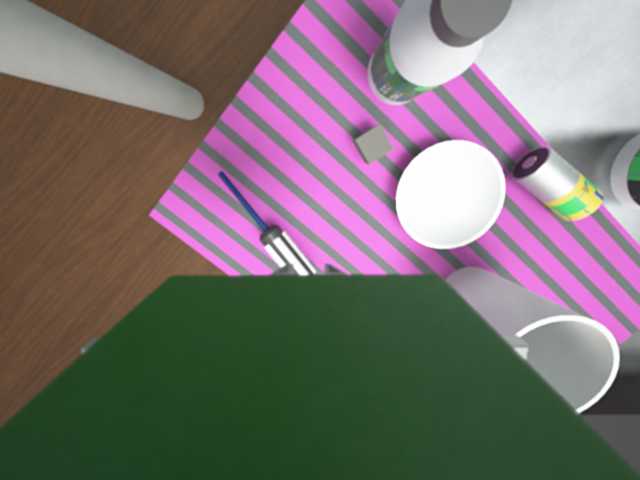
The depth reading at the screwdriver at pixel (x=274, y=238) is 26.2 cm.
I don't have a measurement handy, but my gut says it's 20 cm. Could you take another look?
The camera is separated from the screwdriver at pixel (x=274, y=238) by 26.2 cm.
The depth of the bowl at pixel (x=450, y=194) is 27.2 cm.
